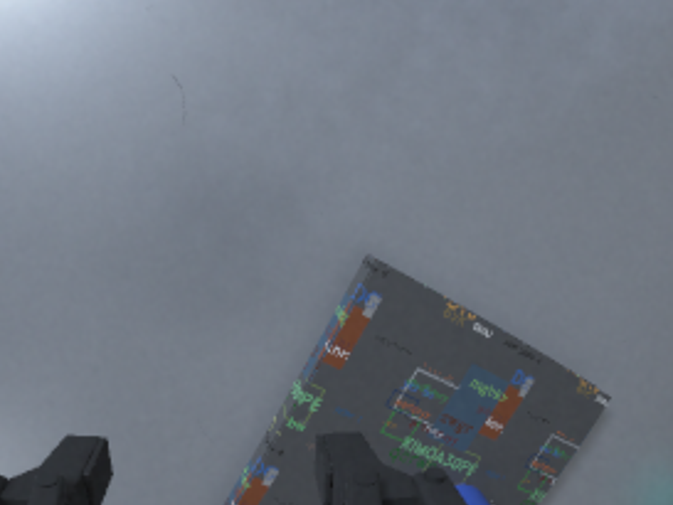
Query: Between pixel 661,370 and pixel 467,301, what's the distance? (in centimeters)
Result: The Euclidean distance from pixel 661,370 to pixel 467,301 measures 15 cm.
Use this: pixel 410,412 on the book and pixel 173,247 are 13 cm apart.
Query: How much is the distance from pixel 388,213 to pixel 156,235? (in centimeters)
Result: Between pixel 388,213 and pixel 156,235, the distance is 10 cm.
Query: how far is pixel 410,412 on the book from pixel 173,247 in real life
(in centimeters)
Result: A string stretched from pixel 410,412 on the book to pixel 173,247 would measure 13 cm.
